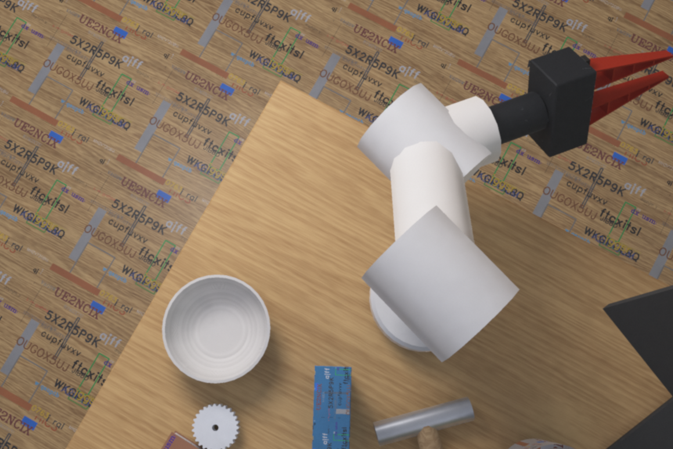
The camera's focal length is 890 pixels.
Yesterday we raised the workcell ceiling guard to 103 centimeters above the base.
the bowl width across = 12 centimeters
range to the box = 84.5 centimeters
